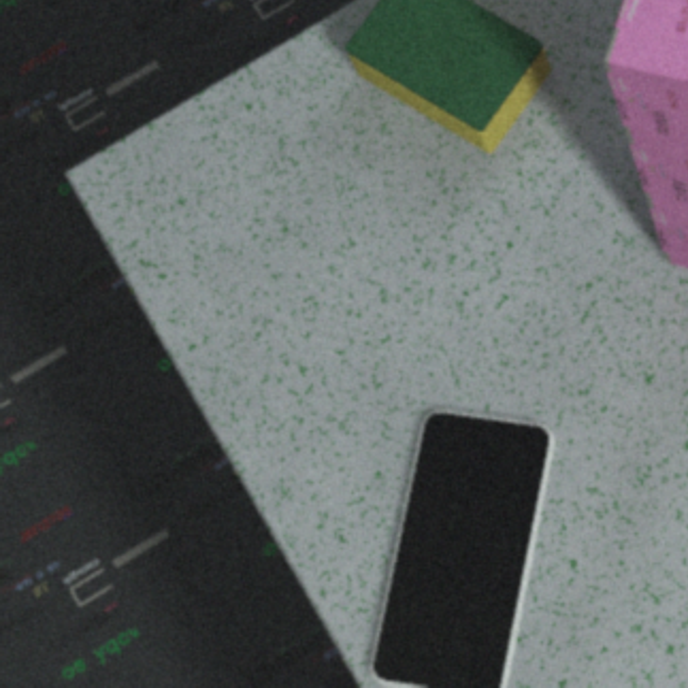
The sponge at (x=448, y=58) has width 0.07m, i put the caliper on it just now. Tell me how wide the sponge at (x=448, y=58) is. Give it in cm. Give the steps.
Physical size = 7.0 cm (given)
So the width is 7.0 cm.
